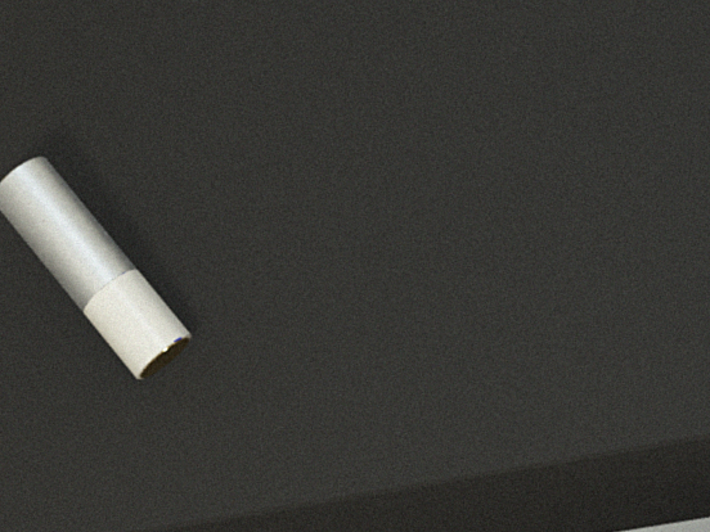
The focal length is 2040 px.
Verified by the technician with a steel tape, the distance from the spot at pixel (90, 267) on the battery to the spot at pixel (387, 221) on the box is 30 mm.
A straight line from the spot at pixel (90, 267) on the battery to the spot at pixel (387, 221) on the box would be 30 mm long.
